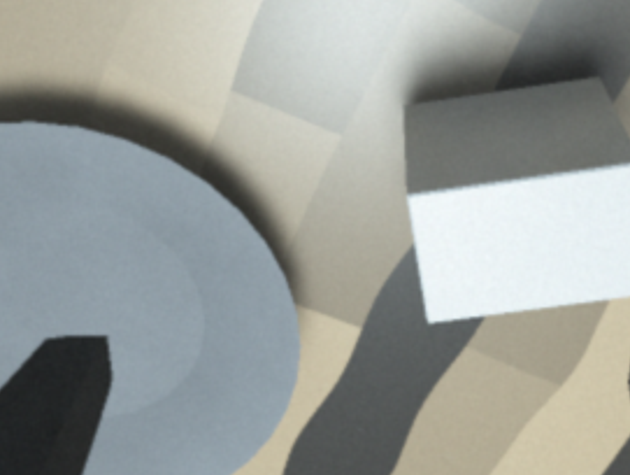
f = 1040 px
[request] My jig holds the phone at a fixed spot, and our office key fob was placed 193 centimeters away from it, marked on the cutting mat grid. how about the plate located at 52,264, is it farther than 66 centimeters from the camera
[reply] no
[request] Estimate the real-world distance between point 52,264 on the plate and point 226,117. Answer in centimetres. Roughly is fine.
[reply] About 9 centimeters, straight-line.
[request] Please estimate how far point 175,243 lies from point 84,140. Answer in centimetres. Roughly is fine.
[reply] Close to 6 centimeters.
